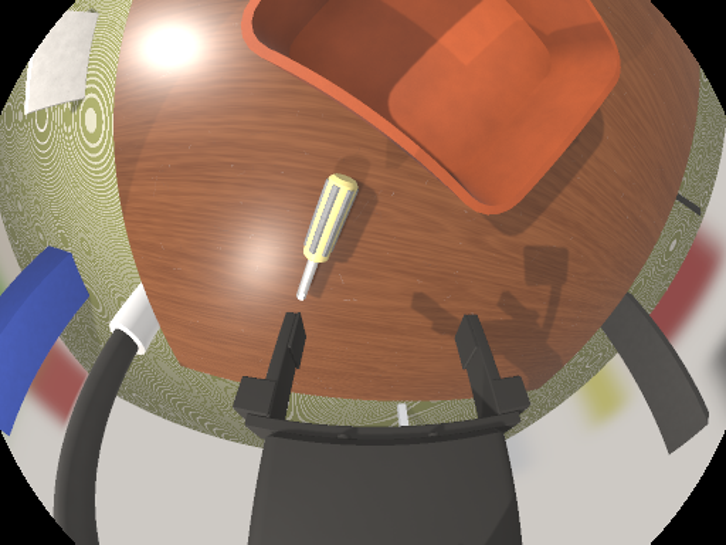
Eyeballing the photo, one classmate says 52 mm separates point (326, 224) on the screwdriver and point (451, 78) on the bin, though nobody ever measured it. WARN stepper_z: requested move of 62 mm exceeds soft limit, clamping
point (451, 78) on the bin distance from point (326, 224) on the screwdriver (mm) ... 154
